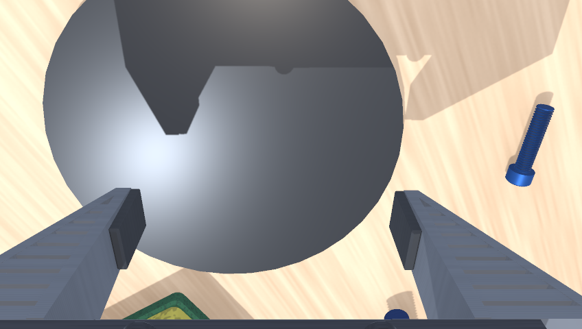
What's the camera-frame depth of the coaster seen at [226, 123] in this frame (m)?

0.125m

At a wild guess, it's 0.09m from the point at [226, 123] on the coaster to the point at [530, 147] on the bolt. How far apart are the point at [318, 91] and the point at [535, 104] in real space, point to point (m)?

0.067m

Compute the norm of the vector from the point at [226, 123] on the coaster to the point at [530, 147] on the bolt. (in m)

0.092m

